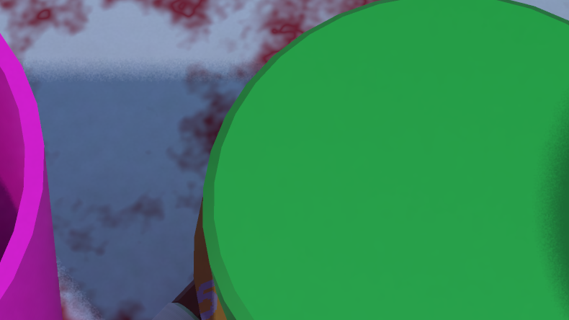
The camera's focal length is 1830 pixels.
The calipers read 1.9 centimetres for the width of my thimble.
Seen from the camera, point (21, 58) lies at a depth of 42.2 centimetres.
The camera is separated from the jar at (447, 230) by 28.5 centimetres.
